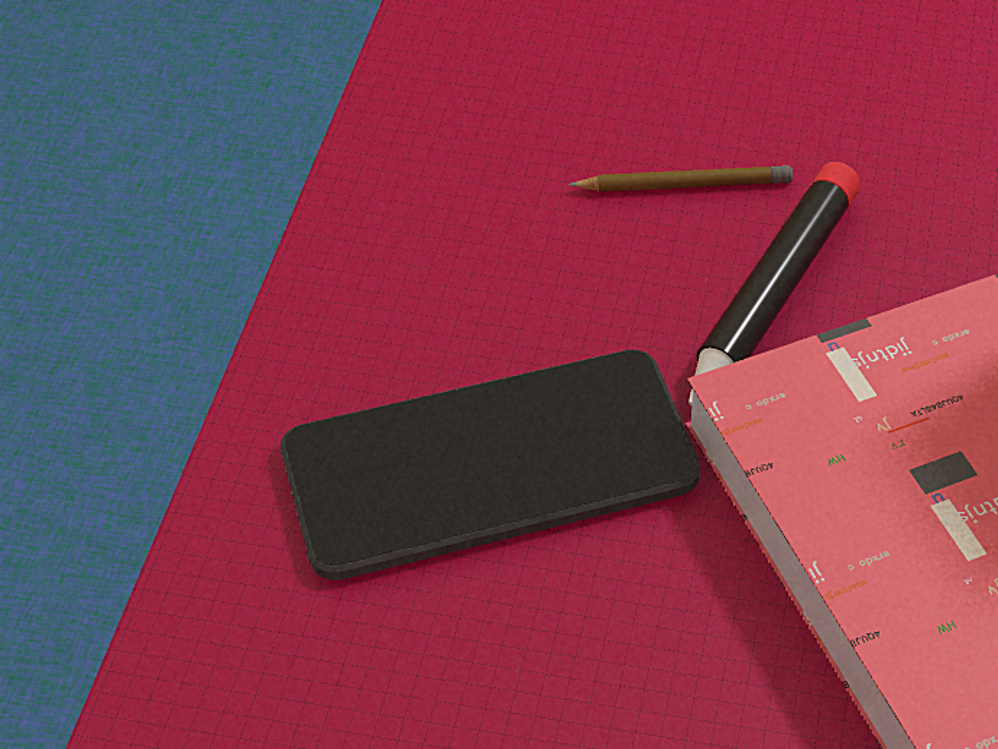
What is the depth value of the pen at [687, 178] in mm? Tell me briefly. 831 mm or so.
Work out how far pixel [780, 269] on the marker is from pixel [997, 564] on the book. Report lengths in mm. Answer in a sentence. That's roughly 170 mm.
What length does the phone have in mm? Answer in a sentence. It's 150 mm long.
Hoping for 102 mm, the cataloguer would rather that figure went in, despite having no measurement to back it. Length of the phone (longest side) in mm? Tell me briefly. 150 mm.
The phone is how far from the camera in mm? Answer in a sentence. I'd estimate 727 mm.
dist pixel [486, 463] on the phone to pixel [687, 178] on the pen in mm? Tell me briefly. Straight line: 179 mm.
